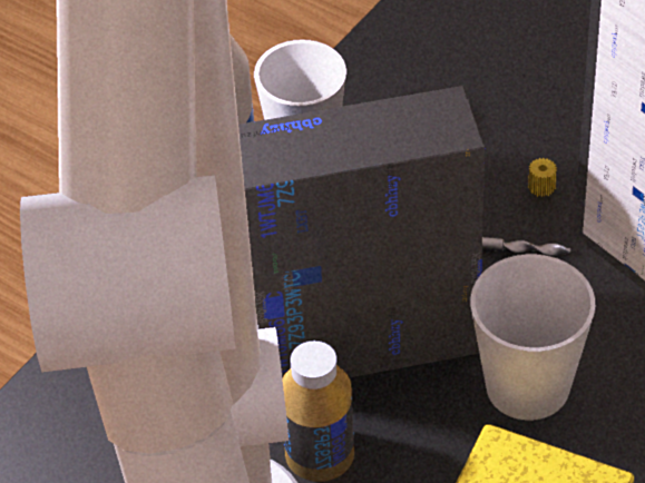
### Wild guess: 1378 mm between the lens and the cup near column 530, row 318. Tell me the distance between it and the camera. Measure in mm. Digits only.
1585

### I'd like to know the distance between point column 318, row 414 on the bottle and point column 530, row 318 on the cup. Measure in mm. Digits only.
189

